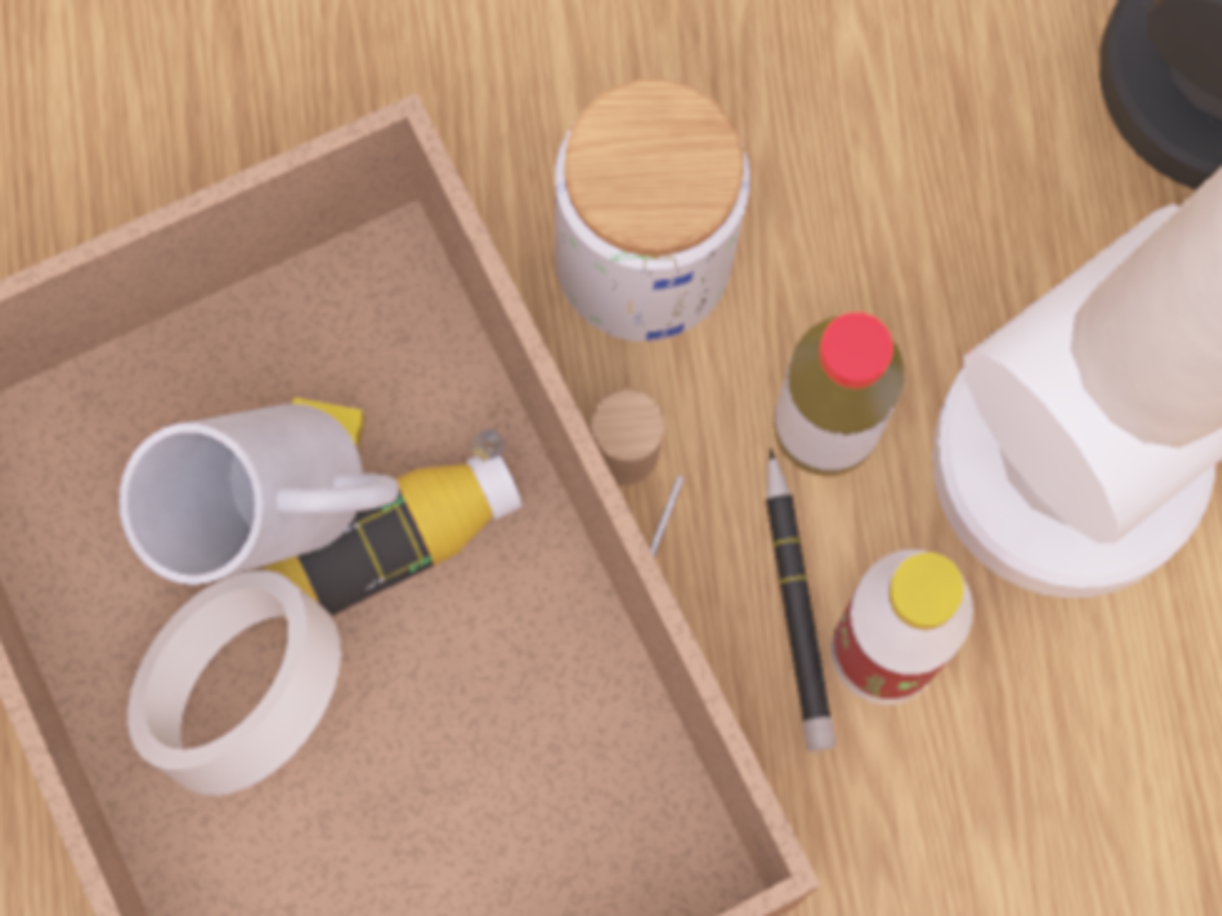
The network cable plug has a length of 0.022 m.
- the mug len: 0.1 m.
